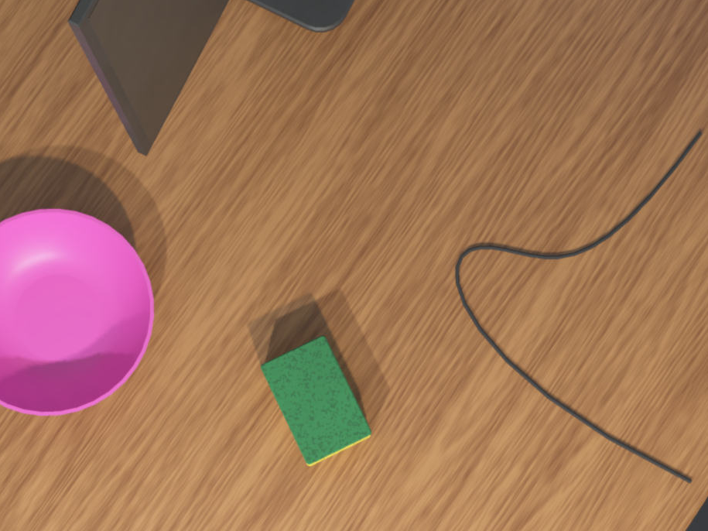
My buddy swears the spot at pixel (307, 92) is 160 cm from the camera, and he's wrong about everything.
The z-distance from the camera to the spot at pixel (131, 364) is 137.3 cm.
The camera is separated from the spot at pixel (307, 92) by 145.2 cm.
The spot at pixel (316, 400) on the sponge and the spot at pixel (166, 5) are 37 cm apart.
